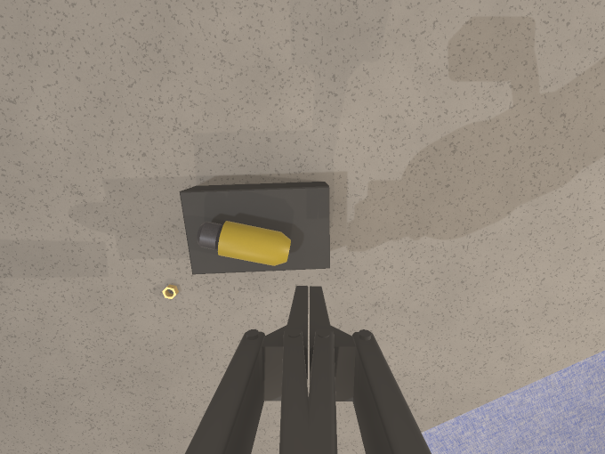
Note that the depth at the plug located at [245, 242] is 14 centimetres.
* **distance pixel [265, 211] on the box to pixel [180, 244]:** 7.2 centimetres
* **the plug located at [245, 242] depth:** 14 centimetres
